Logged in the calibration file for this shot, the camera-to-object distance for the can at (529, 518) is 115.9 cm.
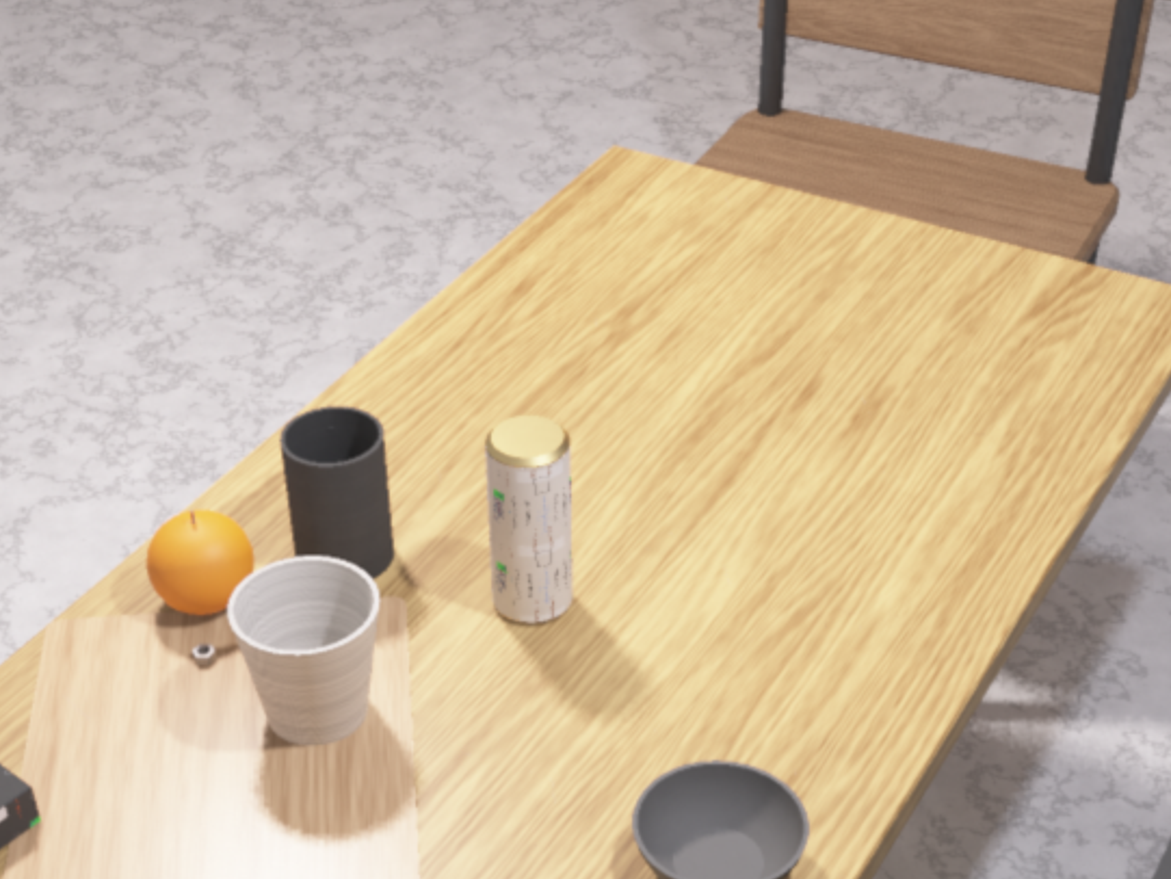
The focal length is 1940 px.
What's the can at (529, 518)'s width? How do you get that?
Distance from the camera ≈ 115.9 cm (as stated)
Opposite edges: (490, 519), (570, 519)
Apparent size = 570 - 490 = 80 px
True size = distance from the camera * apparent size / focal length = 115.9 * 80 / 1940 = 4.8 cm
